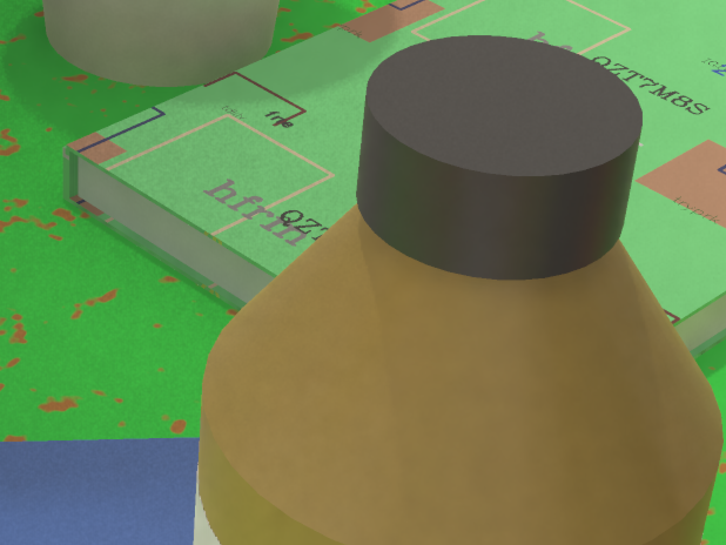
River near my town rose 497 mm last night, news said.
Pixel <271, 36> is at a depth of 518 mm.
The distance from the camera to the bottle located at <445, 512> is 236 mm.
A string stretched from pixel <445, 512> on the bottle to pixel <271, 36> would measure 295 mm.
